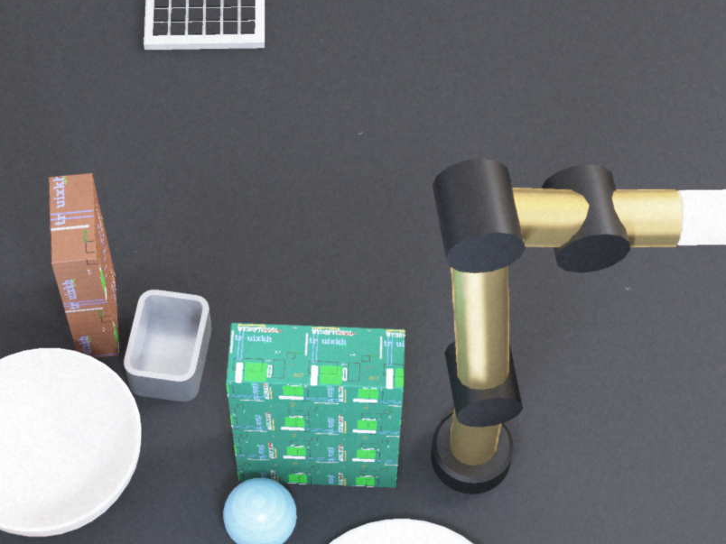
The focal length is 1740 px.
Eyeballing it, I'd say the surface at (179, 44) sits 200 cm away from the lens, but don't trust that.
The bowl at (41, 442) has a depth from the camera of 165 cm.
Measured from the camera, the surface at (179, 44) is 188 cm away.
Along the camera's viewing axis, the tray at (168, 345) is 171 cm out.
